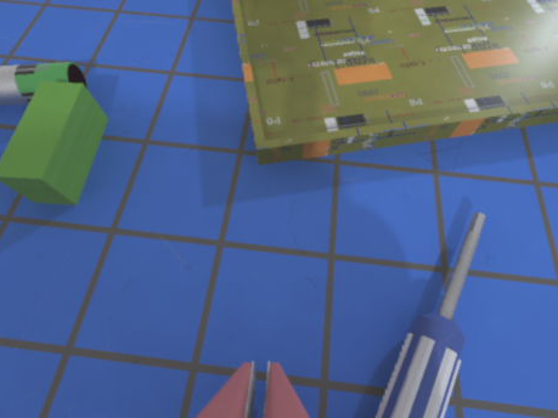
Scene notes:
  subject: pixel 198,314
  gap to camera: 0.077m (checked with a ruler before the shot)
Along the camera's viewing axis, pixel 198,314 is 0.077m out.
